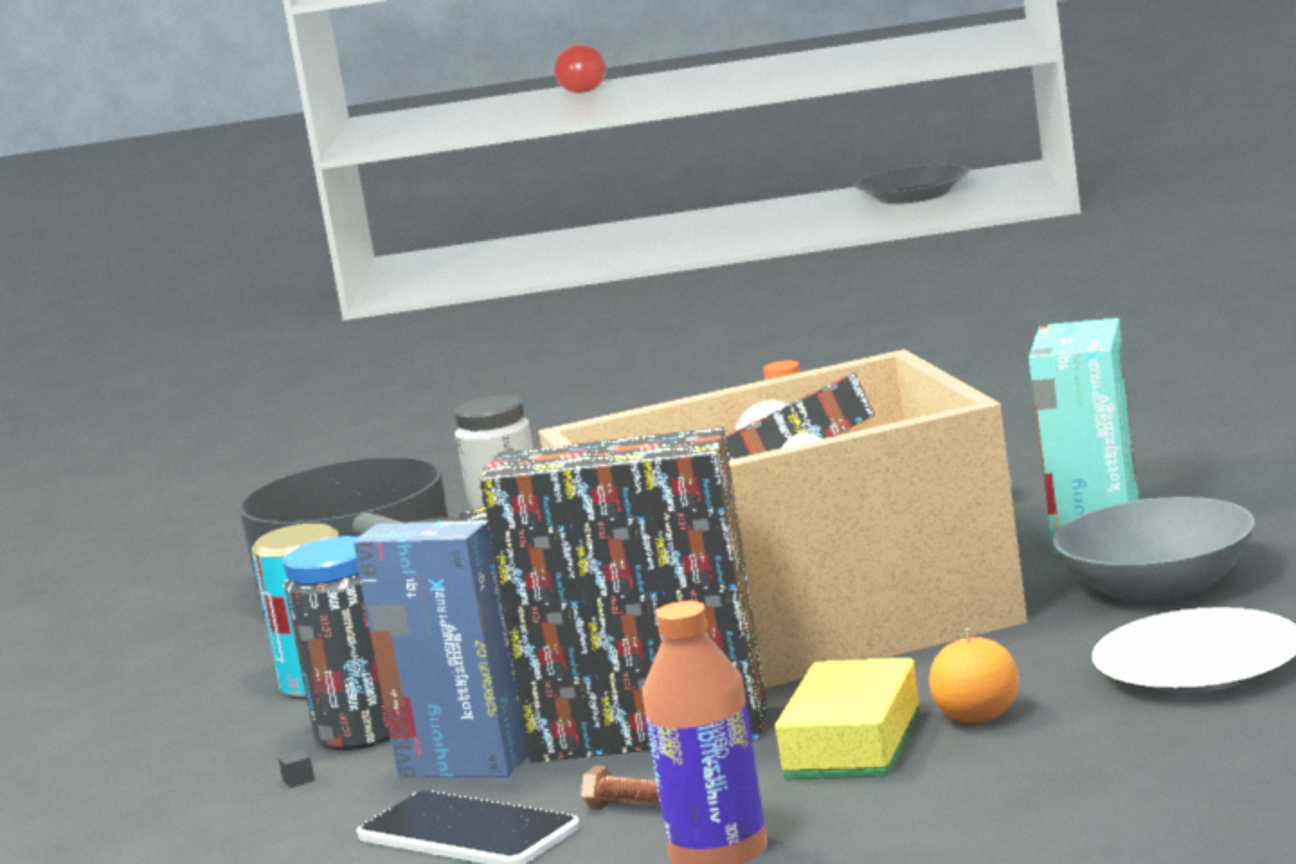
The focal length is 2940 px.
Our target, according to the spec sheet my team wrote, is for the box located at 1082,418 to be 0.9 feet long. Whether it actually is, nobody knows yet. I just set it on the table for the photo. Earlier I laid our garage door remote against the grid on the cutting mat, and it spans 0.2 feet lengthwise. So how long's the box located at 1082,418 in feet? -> That's around 0.5 feet.
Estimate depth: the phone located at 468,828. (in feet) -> That's 6.3 feet.
